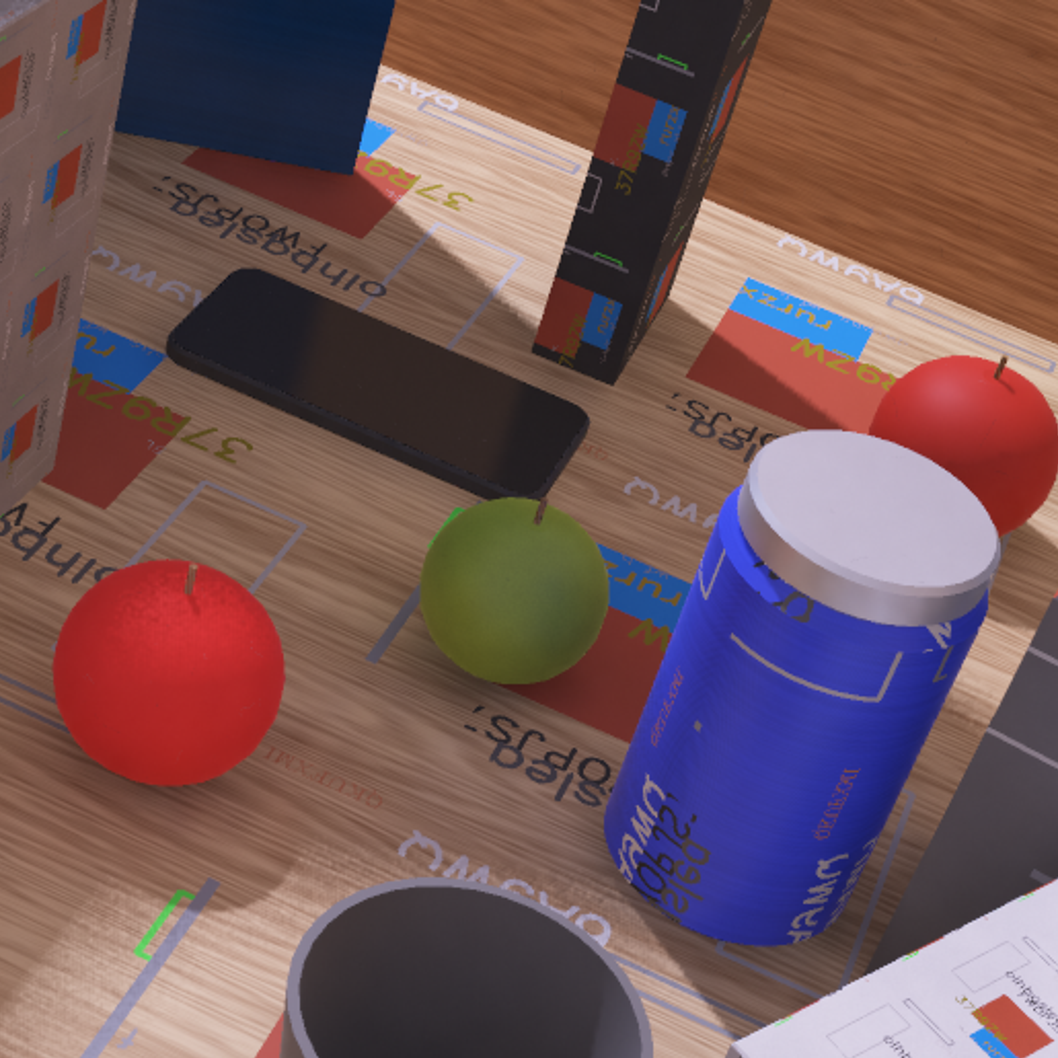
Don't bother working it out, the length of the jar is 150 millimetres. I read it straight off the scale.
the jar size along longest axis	150 millimetres
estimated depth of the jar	664 millimetres
